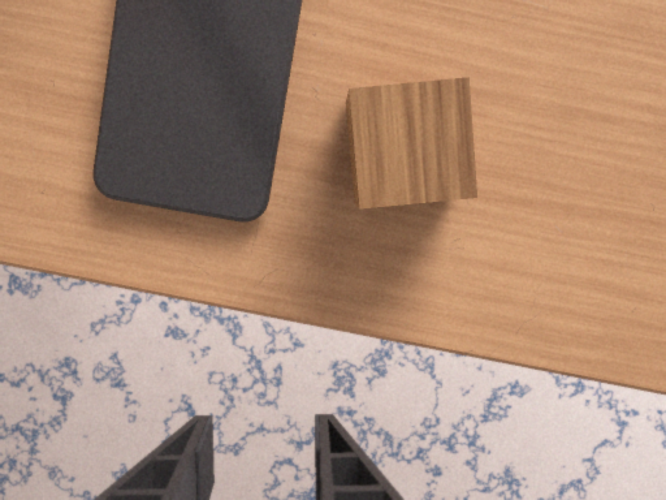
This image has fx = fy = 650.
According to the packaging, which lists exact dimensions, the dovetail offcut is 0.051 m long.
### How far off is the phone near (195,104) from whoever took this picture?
~0.279 m

